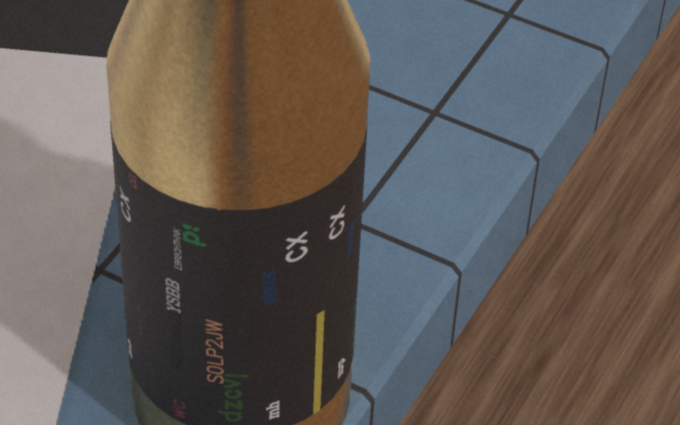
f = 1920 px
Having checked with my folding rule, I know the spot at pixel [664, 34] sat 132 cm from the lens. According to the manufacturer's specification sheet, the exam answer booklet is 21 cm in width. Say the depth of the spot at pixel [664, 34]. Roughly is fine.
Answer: Based on your figure, 132 cm.
